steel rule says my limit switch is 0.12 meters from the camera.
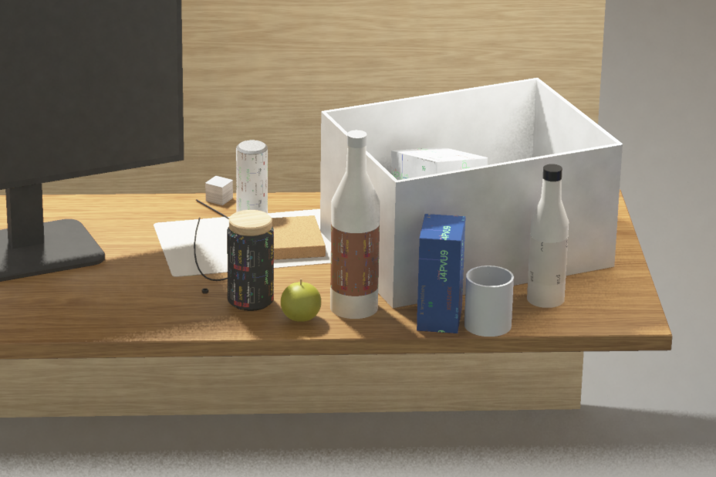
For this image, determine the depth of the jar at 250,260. 3.97 meters
